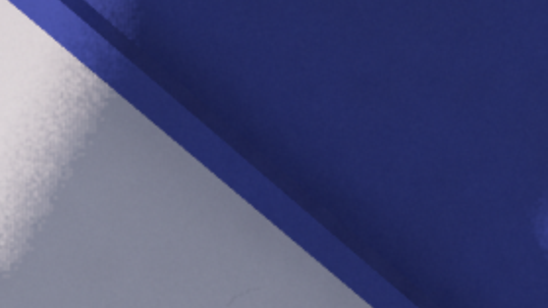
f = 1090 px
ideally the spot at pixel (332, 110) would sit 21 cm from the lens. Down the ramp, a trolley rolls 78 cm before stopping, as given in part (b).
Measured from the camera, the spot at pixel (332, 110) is 22.4 cm away.
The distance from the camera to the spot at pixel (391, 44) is 21.8 cm.
